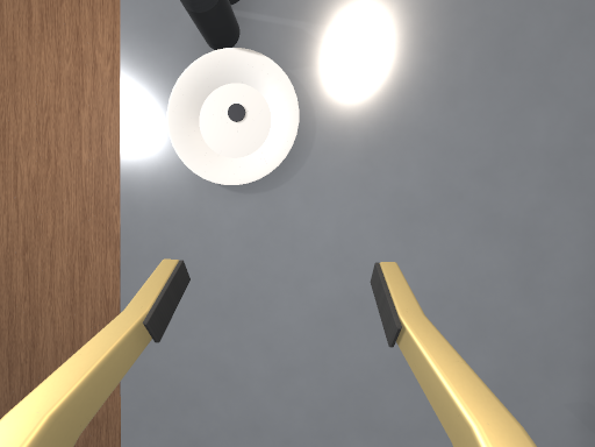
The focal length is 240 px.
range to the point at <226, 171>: 0.328 m.
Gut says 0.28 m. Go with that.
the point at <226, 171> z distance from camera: 0.328 m.
